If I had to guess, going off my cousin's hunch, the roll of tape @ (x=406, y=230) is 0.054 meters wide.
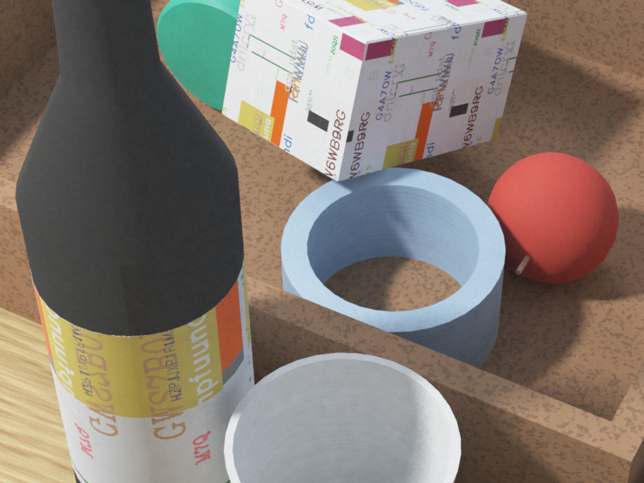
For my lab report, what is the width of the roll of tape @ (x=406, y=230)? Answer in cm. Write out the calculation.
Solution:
Depth ~ 75.8 cm
Edges: (297, 206), (502, 289)
Apparent size = sqrt((502 - 297)**2 + (289 - 206)**2) = 221 px
Focal length ~ 1720 px
Actual size = depth * apparent size / focal length = 75.8 * 221 / 1720 = 9.7 cm
